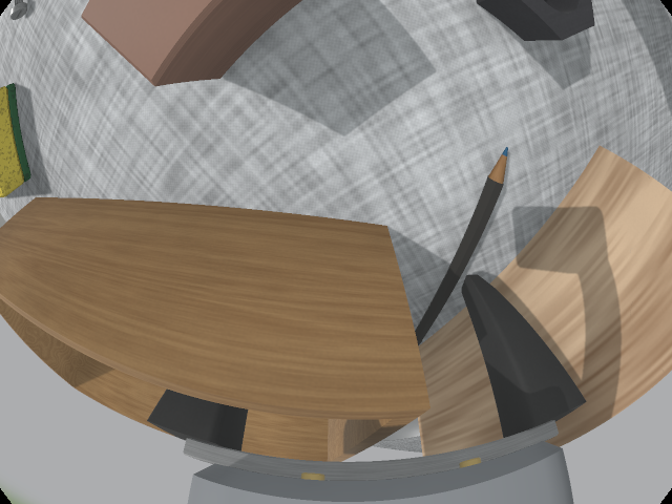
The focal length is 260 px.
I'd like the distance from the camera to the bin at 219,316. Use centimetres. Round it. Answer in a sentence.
Measured from the camera, the bin at 219,316 is 6 centimetres away.

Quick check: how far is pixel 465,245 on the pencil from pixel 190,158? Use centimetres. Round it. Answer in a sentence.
Between pixel 465,245 on the pencil and pixel 190,158, the distance is 12 centimetres.

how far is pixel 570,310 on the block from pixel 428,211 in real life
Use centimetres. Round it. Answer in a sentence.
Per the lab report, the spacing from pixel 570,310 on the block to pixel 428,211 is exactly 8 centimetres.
The vector from pixel 570,310 on the block to pixel 428,211 has a length of 8 centimetres.

